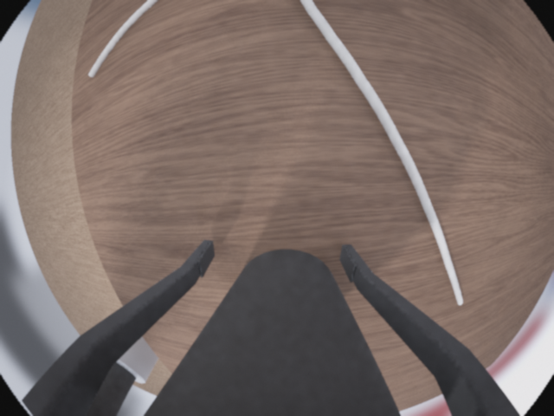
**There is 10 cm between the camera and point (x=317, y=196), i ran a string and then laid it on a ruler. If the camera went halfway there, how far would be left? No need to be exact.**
That comes to 5 cm.

